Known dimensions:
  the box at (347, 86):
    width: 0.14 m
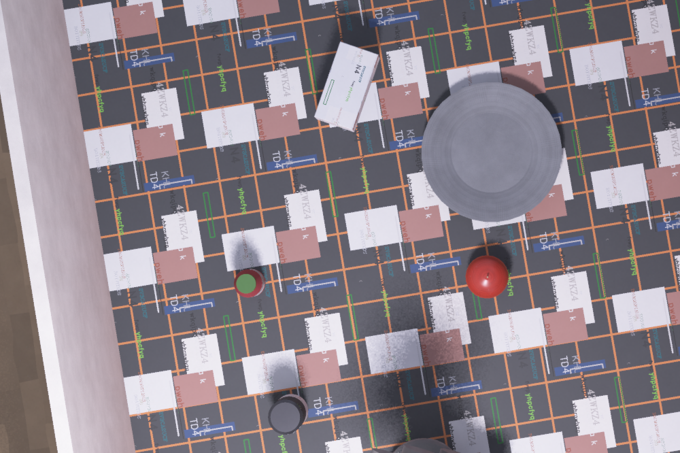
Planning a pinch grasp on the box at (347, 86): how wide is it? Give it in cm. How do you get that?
True size = 14.0 cm (given)
There's nothing to calculate: the width is 14.0 cm.
